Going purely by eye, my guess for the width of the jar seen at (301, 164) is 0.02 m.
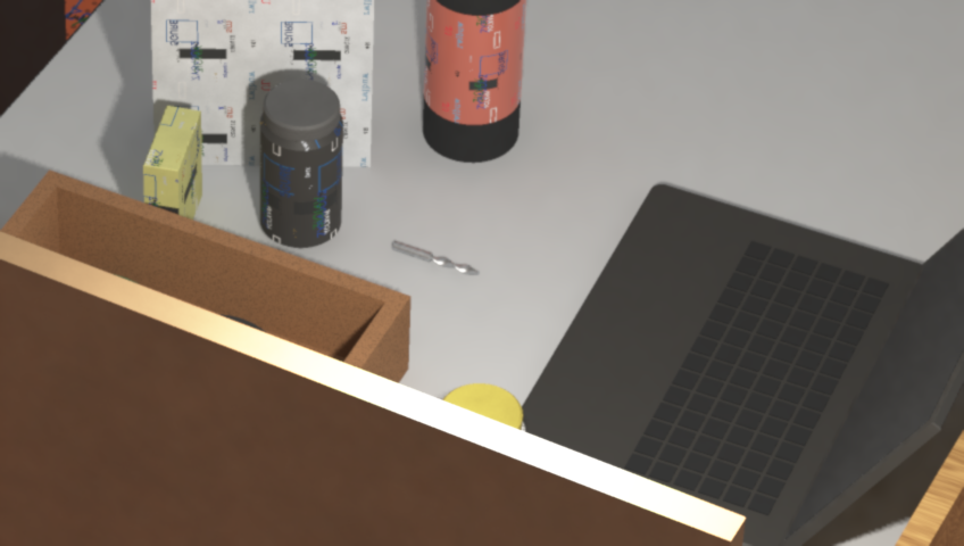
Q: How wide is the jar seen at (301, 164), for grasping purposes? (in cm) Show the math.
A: Depth ≈ 328.9 cm
Opposite edges: (260, 163), (341, 163)
Size in pixels = 341 - 260 = 81 px
Focal length ≈ 4390 px
True size = depth · size in pixels / focal length = 328.9 · 81 / 4390 = 6.1 cm
